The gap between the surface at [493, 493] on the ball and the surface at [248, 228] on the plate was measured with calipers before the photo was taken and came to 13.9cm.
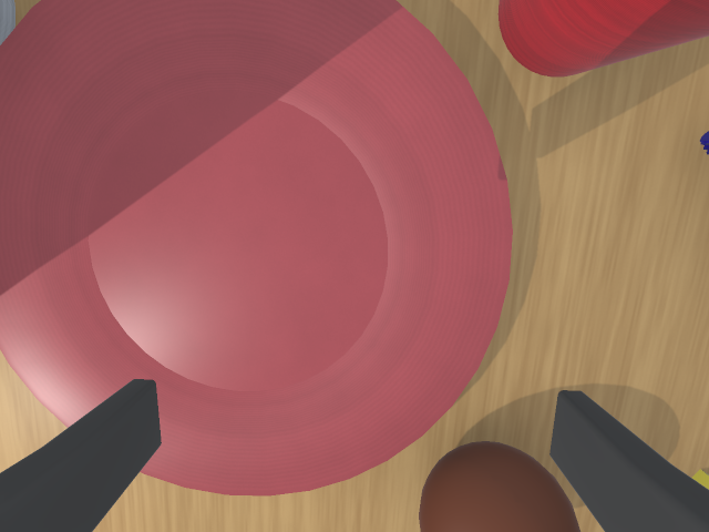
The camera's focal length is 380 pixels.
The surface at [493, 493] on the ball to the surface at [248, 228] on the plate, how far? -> 13.9cm
